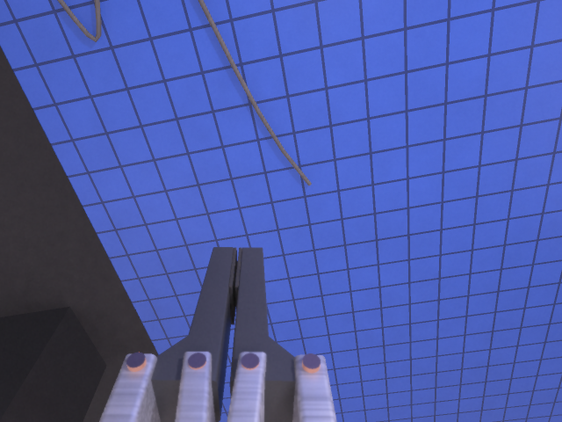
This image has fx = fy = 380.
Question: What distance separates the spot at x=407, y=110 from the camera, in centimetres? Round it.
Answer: The camera sees the spot at x=407, y=110 at a depth of 40 cm.

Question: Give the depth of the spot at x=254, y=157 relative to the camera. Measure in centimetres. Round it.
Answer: The distance between the lens and the spot at x=254, y=157 is 42 cm.

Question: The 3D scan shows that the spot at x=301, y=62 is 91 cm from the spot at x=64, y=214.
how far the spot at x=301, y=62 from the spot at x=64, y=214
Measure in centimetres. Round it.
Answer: Straight-line distance, the spot at x=301, y=62 to the spot at x=64, y=214: 91 cm.

